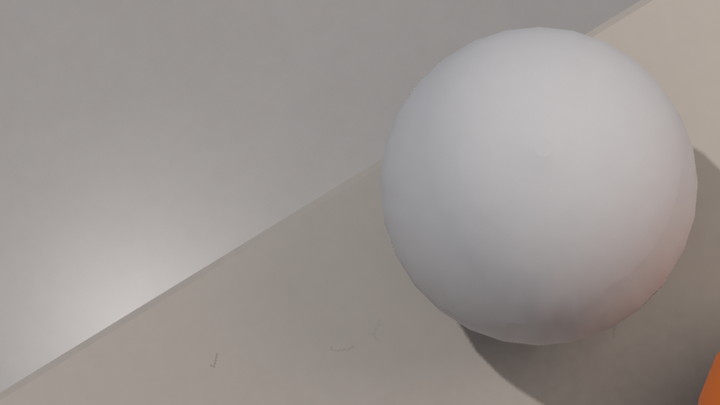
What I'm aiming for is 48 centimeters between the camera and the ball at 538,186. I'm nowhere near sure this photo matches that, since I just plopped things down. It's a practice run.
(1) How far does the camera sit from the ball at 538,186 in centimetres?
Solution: 39.3 centimeters
